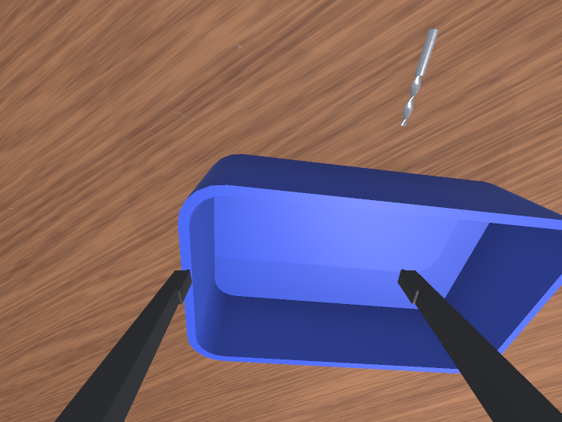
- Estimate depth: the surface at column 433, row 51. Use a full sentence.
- The surface at column 433, row 51 sits 16.6 cm from the camera.
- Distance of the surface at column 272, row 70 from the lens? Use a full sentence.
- Measured from the camera, the surface at column 272, row 70 is 17 cm away.
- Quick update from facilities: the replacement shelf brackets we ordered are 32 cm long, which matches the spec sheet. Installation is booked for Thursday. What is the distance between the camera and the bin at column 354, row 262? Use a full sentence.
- The camera is separated from the bin at column 354, row 262 by 24.6 cm.
